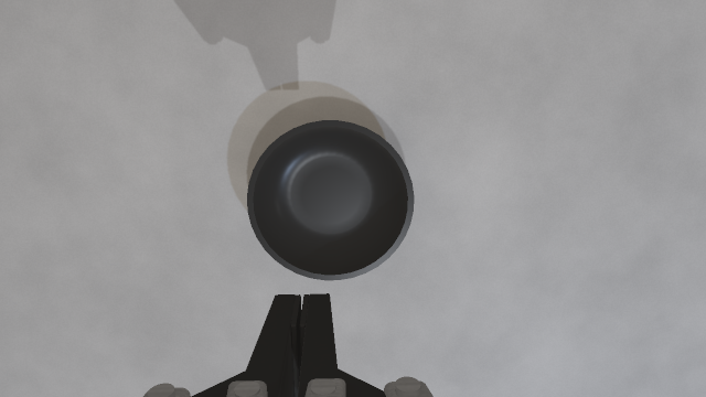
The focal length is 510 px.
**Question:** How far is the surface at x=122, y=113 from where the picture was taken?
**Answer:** About 247 mm

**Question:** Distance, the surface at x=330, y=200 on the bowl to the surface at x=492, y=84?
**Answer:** About 98 mm

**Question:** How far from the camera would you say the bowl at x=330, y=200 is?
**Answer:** About 258 mm

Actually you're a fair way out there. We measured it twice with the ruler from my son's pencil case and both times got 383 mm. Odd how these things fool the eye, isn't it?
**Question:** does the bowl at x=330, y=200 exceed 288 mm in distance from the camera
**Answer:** Yes

